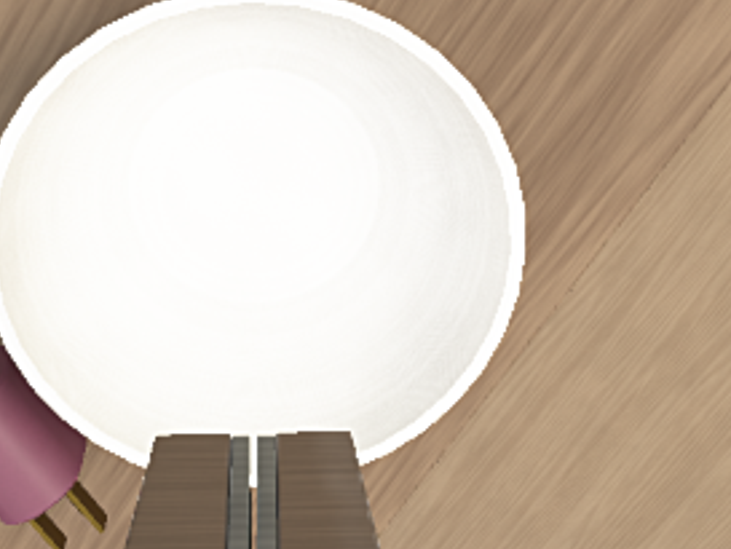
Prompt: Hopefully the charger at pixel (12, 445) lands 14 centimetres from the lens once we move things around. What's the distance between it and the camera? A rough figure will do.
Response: 26 centimetres

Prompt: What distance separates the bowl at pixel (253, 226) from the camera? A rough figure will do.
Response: 27 centimetres

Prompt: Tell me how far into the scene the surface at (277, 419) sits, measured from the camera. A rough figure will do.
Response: 26 centimetres

